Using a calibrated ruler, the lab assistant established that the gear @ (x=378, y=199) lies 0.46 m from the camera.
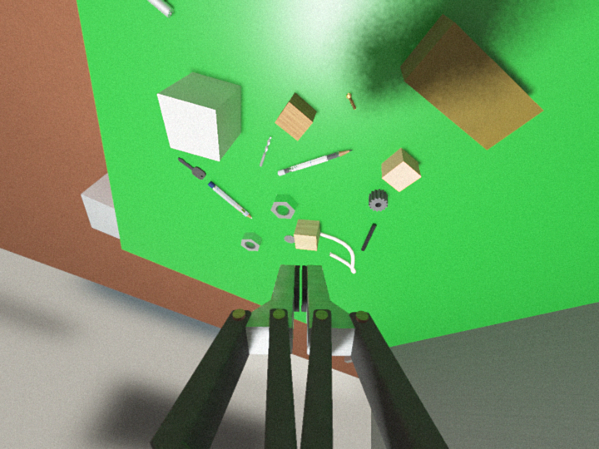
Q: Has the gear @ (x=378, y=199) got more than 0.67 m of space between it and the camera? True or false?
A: false
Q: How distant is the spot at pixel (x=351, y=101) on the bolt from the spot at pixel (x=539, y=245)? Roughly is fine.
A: I get 0.5 m.
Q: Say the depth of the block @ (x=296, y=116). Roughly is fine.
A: The depth is 0.36 m.
